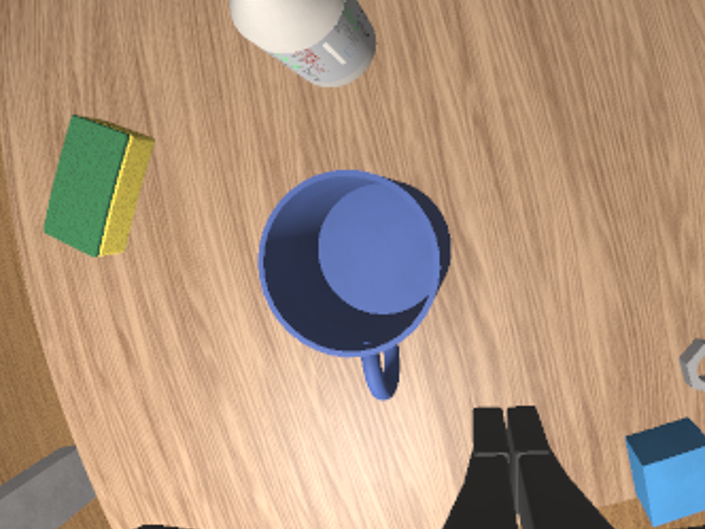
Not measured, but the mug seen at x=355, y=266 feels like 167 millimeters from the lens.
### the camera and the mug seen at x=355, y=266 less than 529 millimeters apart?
Yes.

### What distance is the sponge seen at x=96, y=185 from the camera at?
367 millimeters.

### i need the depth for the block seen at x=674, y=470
288 millimeters.

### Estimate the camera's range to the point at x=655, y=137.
316 millimeters.

